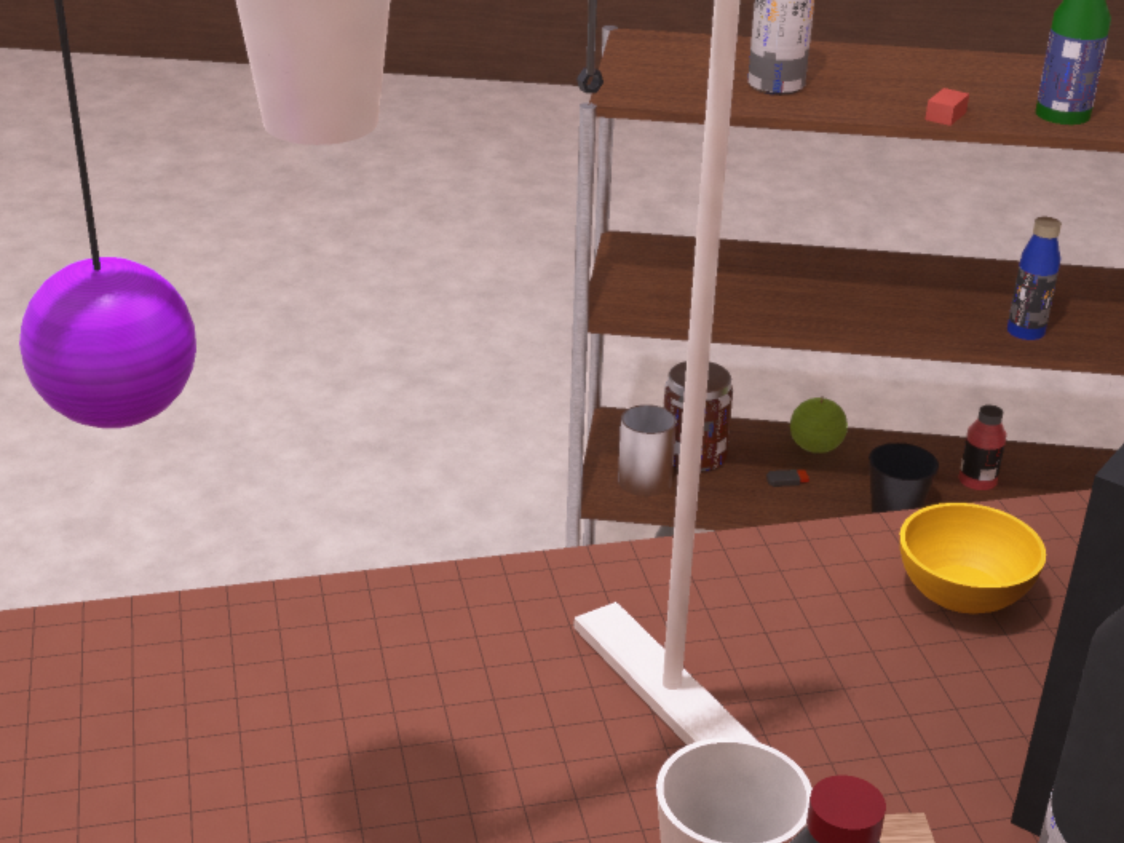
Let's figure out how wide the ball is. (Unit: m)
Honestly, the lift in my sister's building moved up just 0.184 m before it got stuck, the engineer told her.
0.065 m wide.
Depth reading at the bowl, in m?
It's roughly 1.063 m from the lens.
